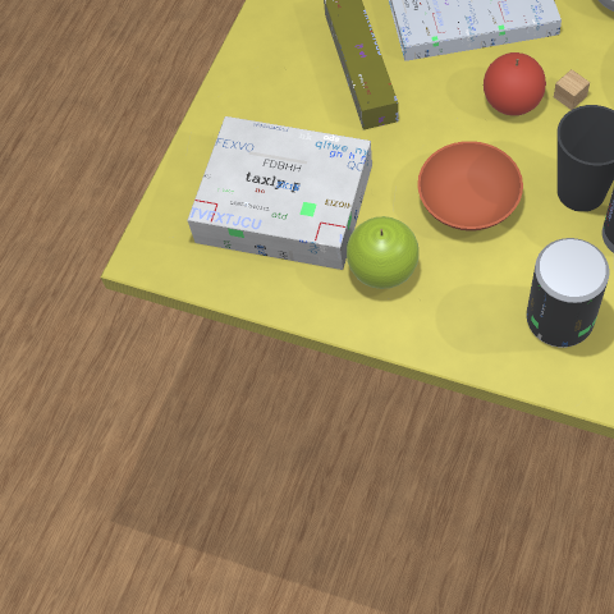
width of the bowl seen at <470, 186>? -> 0.12 m, roughly.
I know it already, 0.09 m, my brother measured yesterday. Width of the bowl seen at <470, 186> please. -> 0.09 m wide.
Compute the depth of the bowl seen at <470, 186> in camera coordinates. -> That's 0.99 m.
